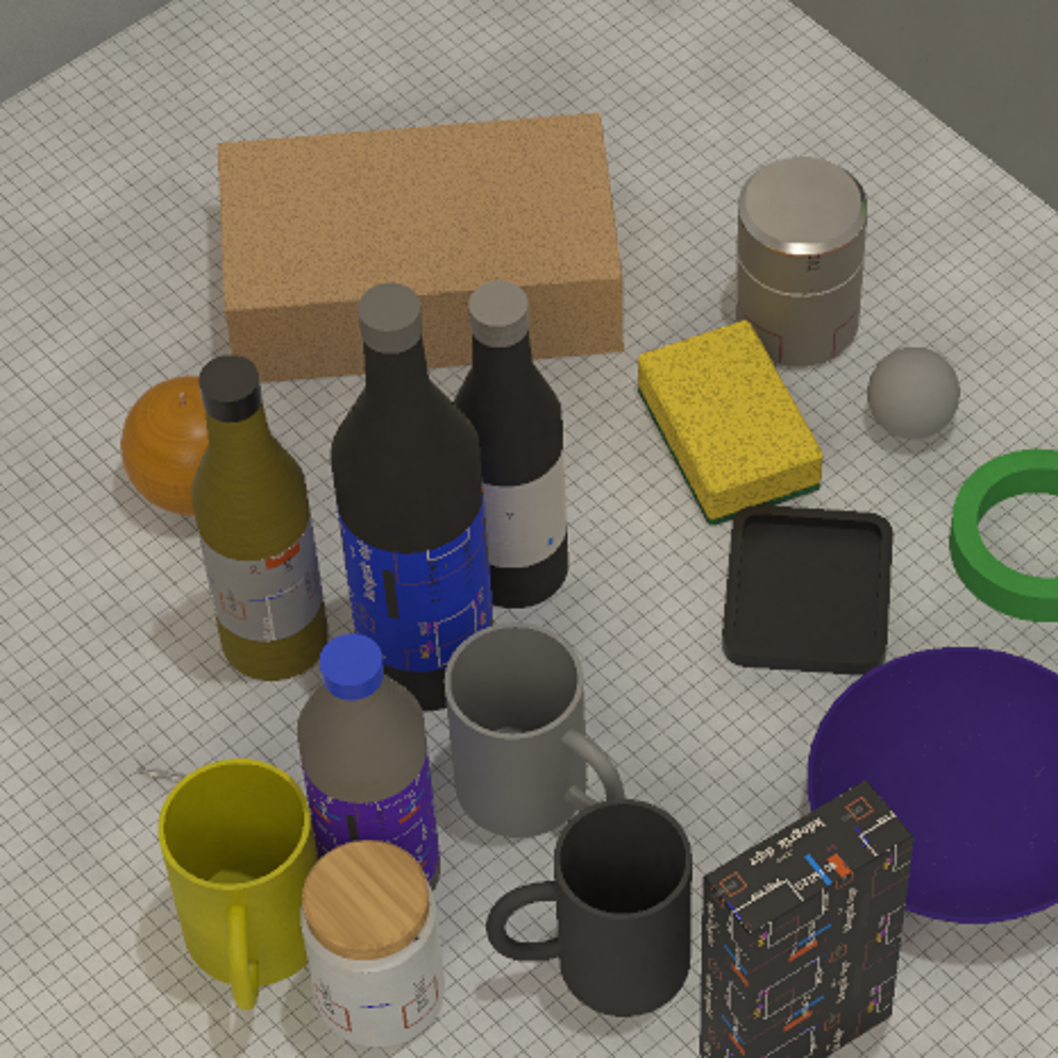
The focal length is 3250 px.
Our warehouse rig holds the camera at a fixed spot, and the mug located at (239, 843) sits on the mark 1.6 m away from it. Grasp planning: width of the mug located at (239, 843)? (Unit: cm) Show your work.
Depth ≈ 160.0 cm (as stated)
Edges: (176, 899), (313, 865)
Apparent span = √((313 − 176)² + (899 − 865)²) = 141 px
True span = depth × apparent span / focal length = 160.0 × 141 / 3250 = 6.9 cm
